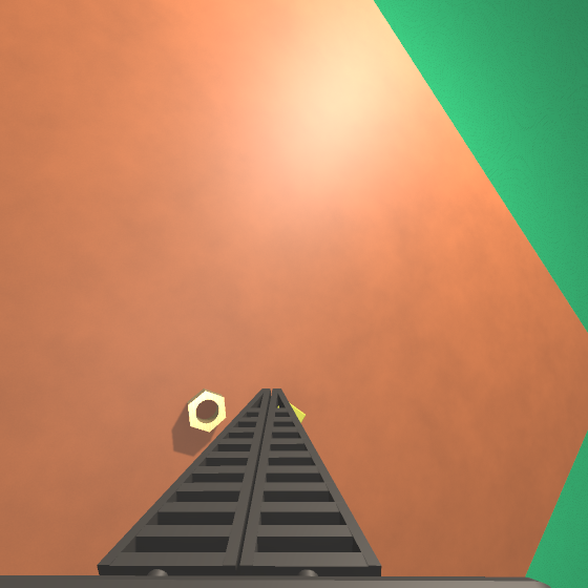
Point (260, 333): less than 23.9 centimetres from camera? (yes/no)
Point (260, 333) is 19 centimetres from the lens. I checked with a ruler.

yes

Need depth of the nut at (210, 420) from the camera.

roughly 16.6 centimetres

